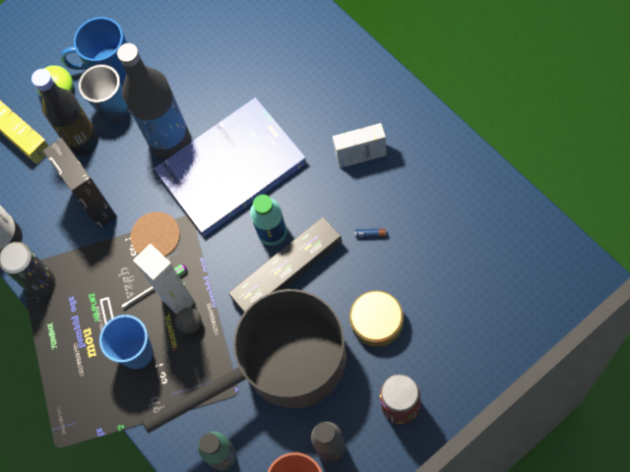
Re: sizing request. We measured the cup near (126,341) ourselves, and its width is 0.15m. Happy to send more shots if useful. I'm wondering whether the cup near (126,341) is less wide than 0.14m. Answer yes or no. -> no
